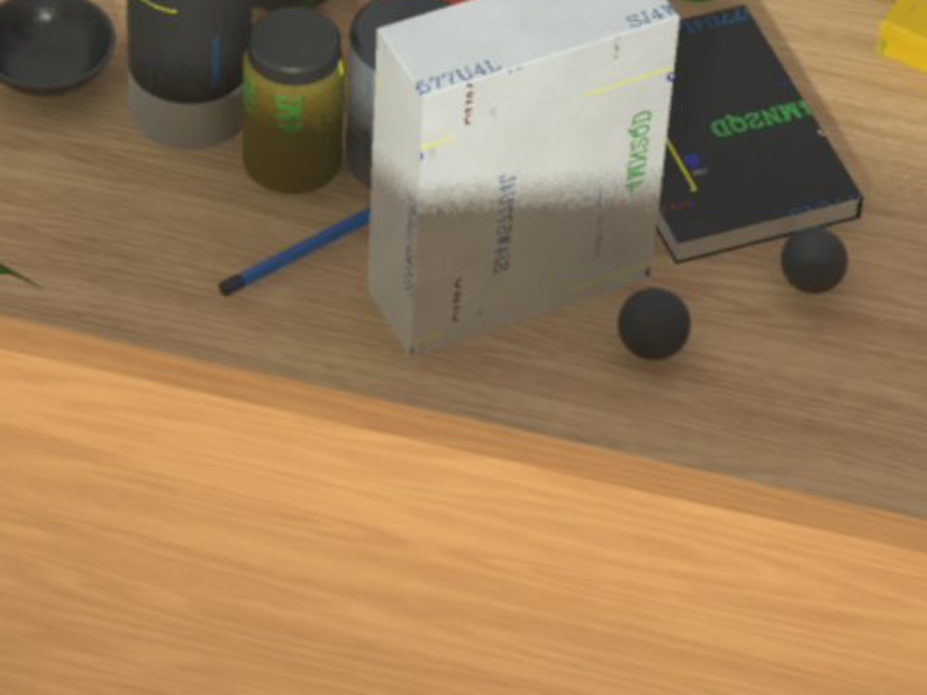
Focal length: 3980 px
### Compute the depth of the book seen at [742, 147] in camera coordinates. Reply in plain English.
About 7.9 ft.

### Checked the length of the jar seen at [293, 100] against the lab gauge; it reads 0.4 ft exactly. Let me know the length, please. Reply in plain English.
No need to estimate: it's 0.4 ft.

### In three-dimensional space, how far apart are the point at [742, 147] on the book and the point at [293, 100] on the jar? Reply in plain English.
It comes to 1 ft.

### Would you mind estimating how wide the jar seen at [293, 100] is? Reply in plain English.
0.2 ft wide.

